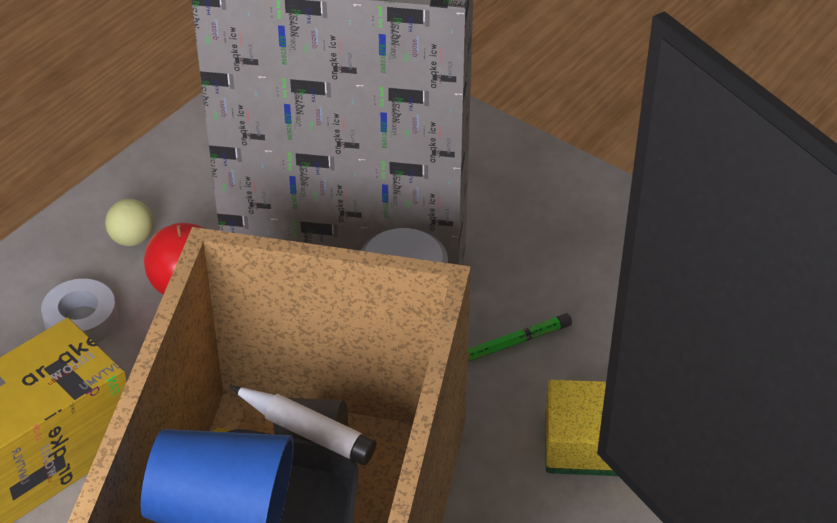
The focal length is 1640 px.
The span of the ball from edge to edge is 3.9 centimeters.
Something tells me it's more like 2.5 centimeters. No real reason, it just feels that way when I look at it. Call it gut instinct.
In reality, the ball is 3.9 centimeters wide.
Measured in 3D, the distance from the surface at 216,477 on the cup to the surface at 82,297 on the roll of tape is 39.2 centimeters.
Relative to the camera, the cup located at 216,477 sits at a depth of 98.7 centimeters.
